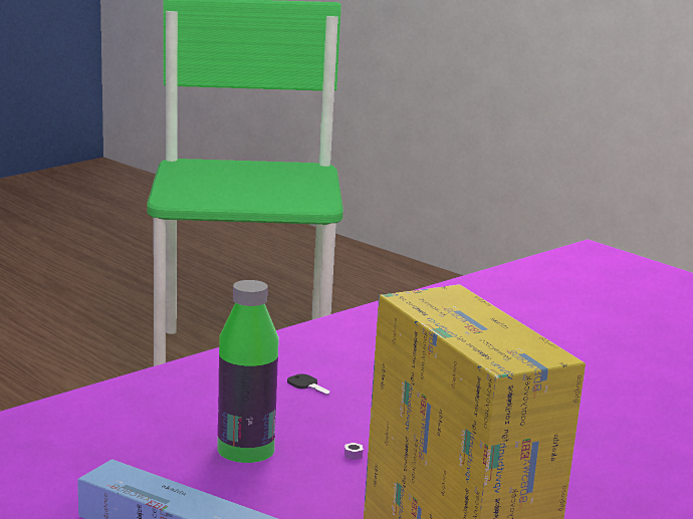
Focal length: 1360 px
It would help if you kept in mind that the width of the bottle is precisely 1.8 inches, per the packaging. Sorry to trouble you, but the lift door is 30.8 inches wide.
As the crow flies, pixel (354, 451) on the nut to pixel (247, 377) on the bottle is 4.4 inches.
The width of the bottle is 1.8 inches.
